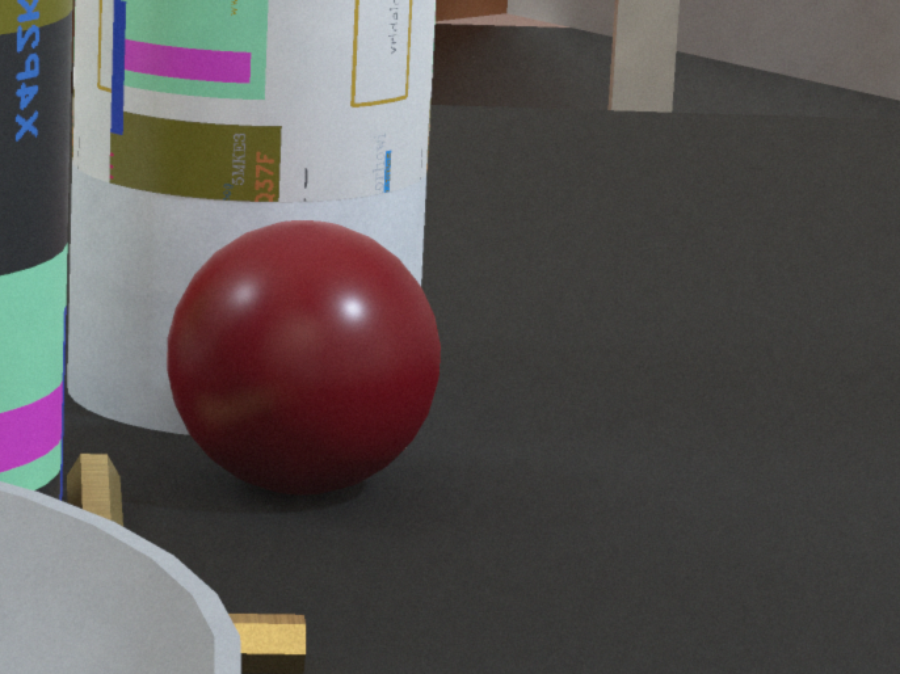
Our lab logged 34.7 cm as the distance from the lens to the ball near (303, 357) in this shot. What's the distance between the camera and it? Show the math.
Depth = 34.7 cm (given)
No estimate is needed, so the answer is 34.7 cm.
